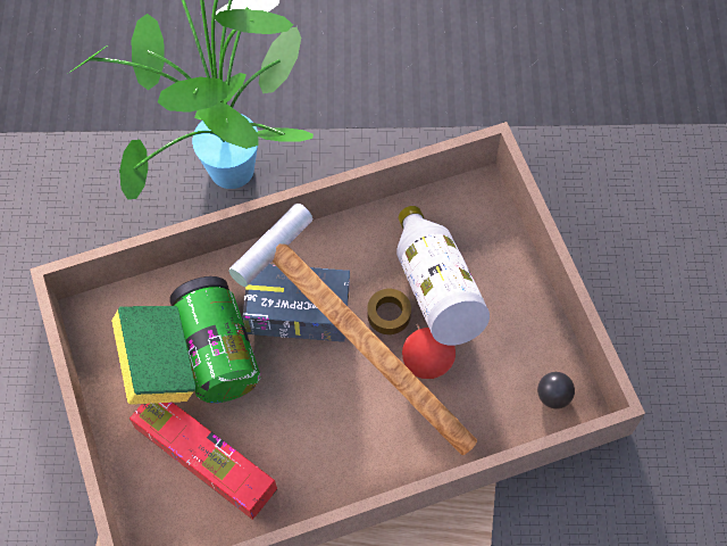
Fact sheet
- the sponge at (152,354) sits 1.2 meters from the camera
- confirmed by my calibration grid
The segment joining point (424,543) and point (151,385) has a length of 0.3 meters.
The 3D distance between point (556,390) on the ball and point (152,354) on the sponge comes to 0.4 meters.
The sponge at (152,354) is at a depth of 1.2 meters.
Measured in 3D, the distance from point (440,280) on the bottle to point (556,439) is 0.2 meters.
